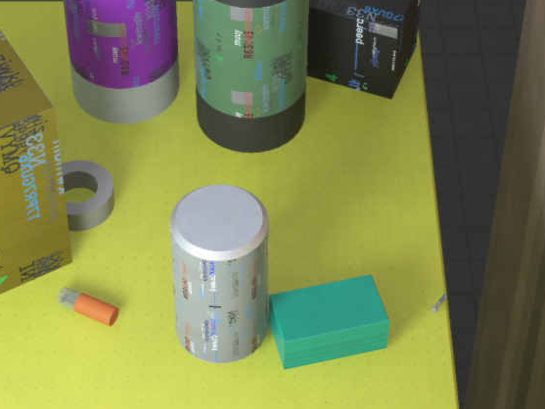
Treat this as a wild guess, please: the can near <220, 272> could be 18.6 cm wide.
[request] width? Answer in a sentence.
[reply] Edge to edge, the can near <220, 272> spans 6.4 cm.
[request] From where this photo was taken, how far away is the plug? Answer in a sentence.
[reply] In camera coordinates, the plug has a depth of 118.3 cm.
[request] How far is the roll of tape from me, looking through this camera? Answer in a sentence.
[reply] The distance between the lens and the roll of tape is 124.3 cm.
